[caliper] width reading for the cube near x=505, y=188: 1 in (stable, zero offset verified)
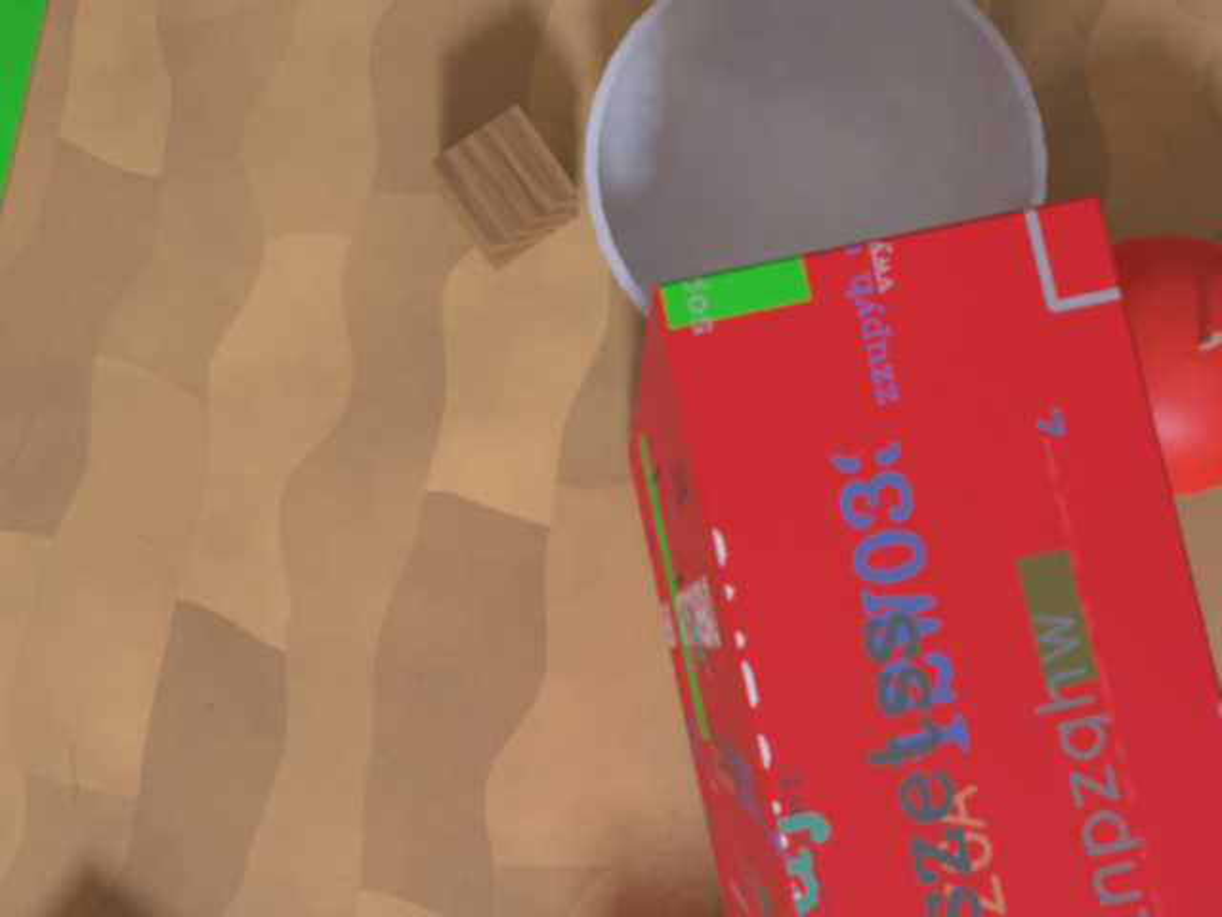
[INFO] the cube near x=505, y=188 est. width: 1 in
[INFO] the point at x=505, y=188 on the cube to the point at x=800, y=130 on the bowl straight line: 3 in
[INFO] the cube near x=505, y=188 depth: 15 in
